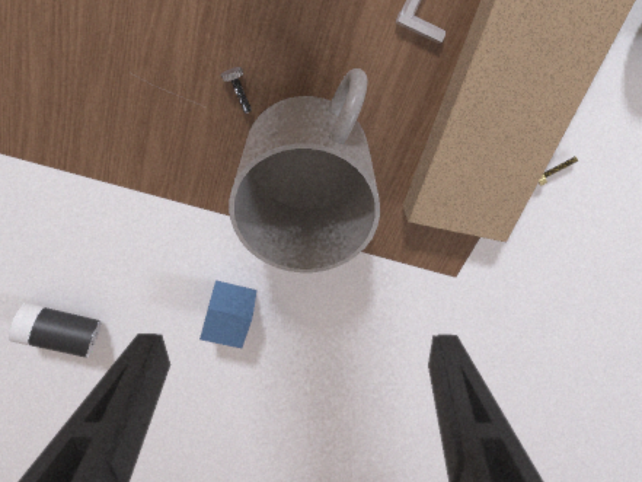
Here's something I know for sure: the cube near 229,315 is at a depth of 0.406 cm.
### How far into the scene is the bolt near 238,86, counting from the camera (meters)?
0.329 m.

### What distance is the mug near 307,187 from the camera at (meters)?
0.376 m.

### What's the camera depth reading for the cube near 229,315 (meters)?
About 0.406 m, going by the photo. Is 0.406 cm a typo?

